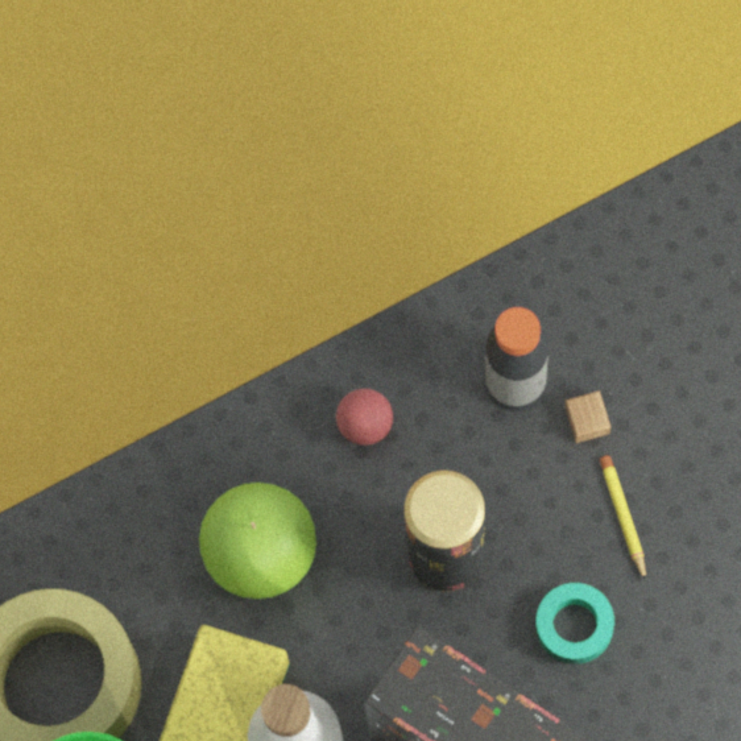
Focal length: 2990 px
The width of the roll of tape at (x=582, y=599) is 0.05 m.
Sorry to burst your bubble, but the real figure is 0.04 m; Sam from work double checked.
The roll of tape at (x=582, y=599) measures 0.04 m across.
